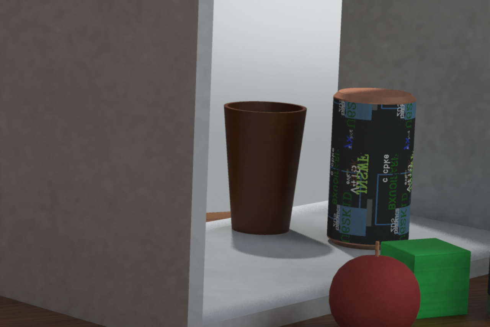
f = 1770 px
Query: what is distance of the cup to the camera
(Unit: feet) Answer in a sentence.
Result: The distance between the lens and the cup is 4.7 feet.
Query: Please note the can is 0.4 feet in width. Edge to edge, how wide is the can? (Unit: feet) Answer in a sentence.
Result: The width of the can is 0.4 feet.
